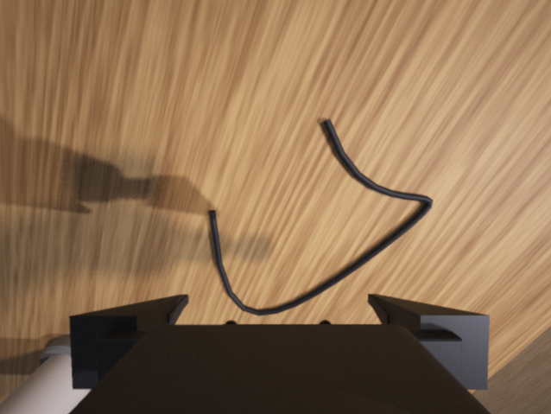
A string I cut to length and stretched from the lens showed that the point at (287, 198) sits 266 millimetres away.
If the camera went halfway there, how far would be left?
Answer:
133 millimetres
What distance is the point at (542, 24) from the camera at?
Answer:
196 millimetres
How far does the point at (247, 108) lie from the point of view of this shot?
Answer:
237 millimetres
